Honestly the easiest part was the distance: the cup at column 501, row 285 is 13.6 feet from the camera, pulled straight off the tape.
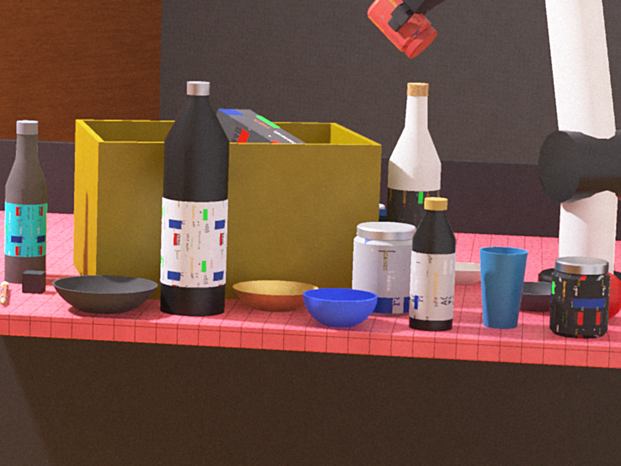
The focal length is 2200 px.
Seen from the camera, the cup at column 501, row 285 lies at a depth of 13.6 feet.
